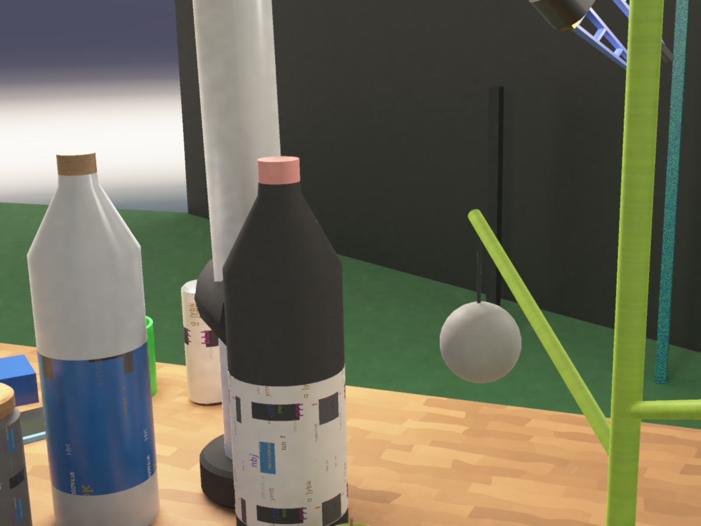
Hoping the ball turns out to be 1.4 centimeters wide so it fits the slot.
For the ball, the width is 4.7 centimeters.
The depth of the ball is 54 centimeters.
